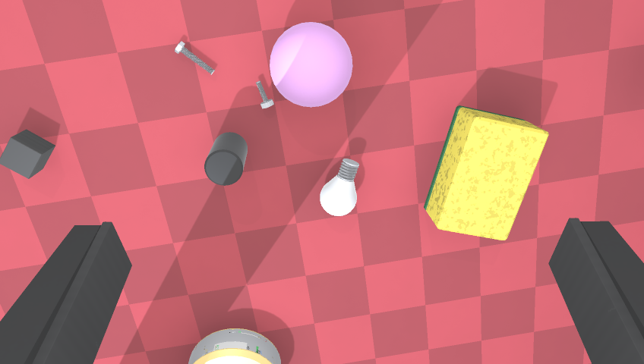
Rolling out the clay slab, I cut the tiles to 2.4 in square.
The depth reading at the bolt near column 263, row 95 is 13.9 in.
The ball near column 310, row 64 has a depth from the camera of 11.7 in.
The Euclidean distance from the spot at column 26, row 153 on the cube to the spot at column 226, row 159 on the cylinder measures 5.7 in.
